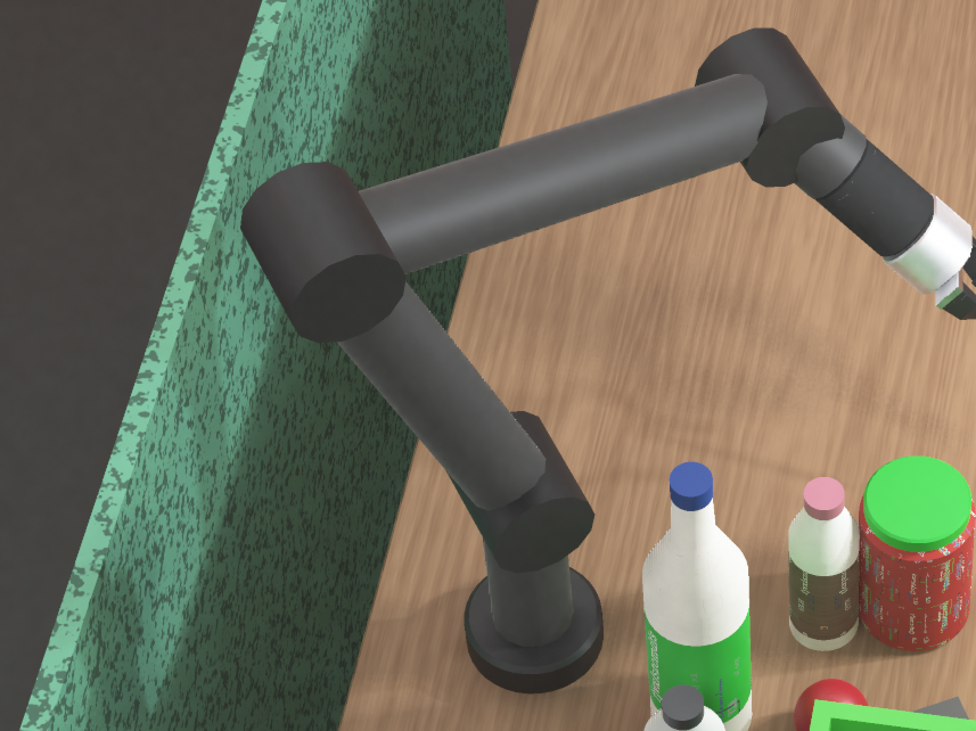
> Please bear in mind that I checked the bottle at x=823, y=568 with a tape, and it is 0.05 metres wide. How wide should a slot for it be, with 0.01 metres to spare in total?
0.06 metres
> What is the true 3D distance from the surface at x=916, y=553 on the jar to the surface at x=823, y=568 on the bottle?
about 0.07 metres
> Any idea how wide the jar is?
about 0.08 metres
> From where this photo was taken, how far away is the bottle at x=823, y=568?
about 2.72 metres
